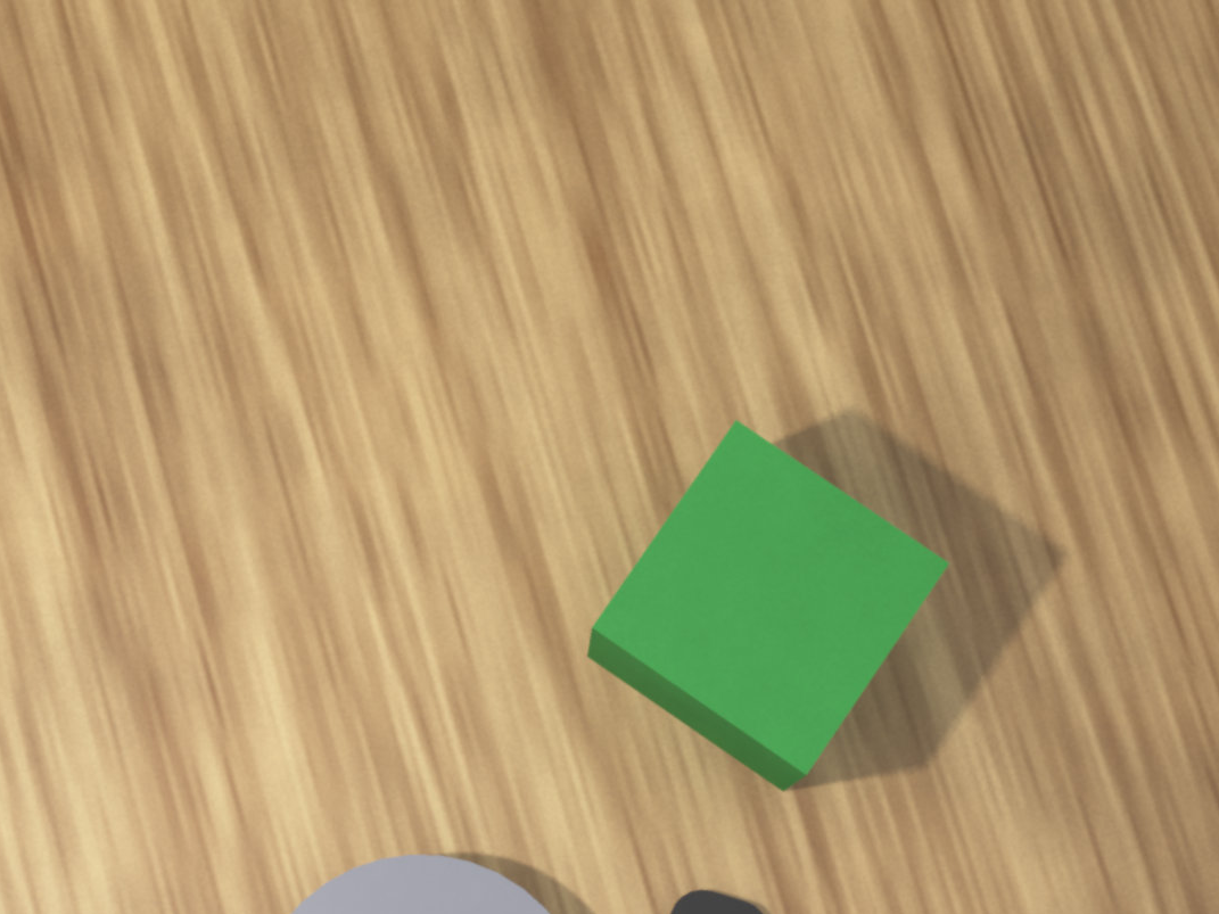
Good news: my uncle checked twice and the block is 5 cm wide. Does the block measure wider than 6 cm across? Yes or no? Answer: no
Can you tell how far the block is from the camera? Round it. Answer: 52 cm
